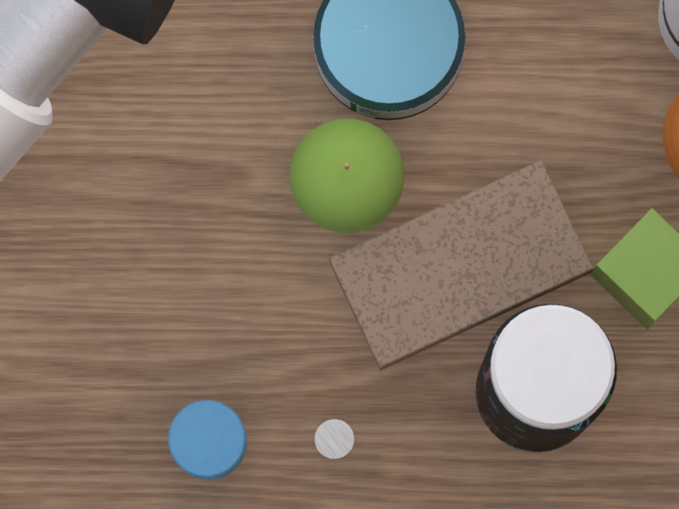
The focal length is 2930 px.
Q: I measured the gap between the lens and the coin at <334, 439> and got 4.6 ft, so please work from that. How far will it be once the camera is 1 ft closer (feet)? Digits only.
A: 3.6
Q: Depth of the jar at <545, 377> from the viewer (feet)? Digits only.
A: 4.2
